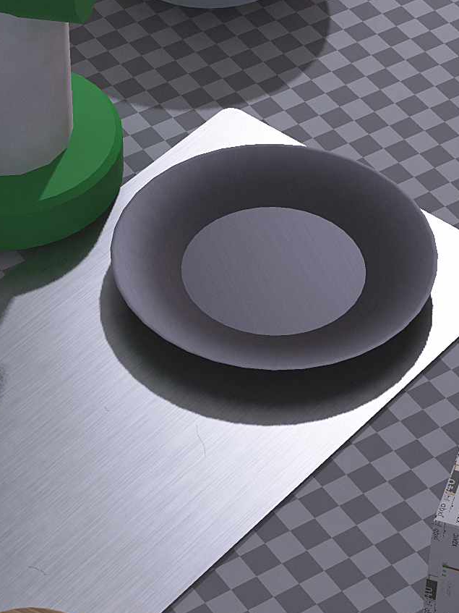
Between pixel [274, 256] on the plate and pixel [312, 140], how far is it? 0.11m
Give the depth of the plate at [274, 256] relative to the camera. 1.33m
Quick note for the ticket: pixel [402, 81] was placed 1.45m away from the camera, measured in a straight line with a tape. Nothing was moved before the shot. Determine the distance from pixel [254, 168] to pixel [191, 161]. 0.04m
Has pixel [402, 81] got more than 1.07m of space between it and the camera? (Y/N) Y
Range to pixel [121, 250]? 1.31m
